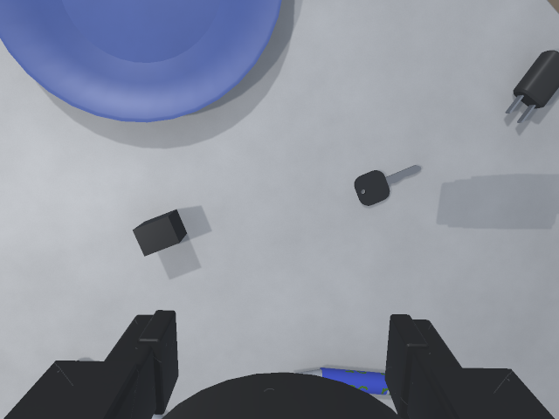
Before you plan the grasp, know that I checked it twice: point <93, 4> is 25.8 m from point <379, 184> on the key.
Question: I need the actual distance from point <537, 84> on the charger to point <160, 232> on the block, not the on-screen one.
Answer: 30.8 cm

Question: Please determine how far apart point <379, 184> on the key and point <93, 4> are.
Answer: That 25.8 m doesn't fit this picture. I'd estimate 25.8 cm.

